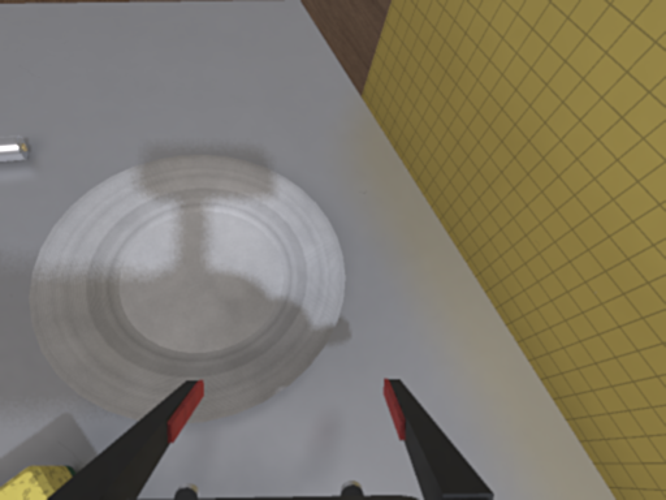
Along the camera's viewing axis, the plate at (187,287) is 0.21 m out.
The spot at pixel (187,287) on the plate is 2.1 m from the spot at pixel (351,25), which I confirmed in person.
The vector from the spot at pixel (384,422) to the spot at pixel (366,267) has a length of 0.1 m.
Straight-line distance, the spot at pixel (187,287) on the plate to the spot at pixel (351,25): 2.1 m.
